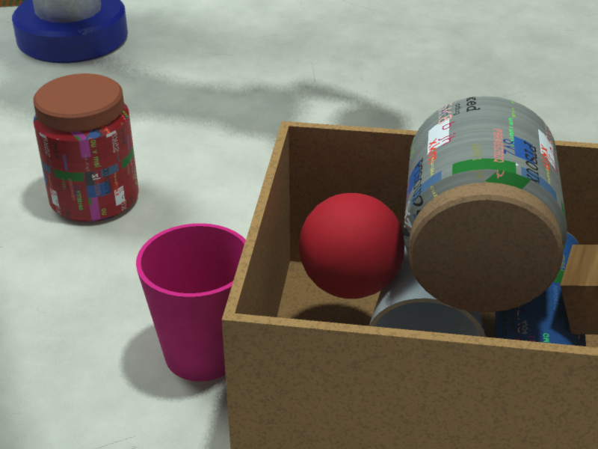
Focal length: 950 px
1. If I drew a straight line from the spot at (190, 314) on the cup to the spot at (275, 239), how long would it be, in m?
~0.084 m
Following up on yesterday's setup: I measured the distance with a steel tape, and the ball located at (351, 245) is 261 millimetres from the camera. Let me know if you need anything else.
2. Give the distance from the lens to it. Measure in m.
0.261 m
